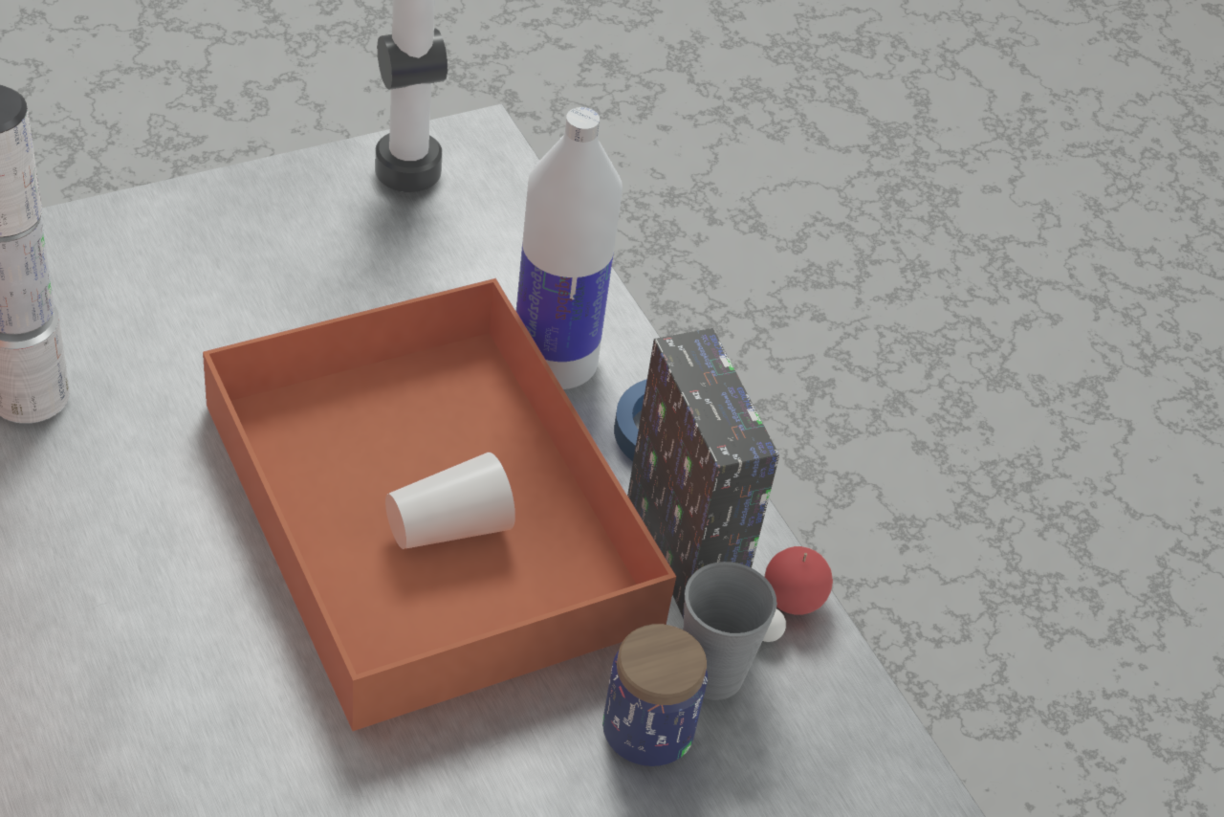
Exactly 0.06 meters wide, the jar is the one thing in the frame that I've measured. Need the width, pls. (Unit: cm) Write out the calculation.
Physical size ≈ 6.0 cm (from the question)
No estimate is needed, so the answer is 6.0 cm.
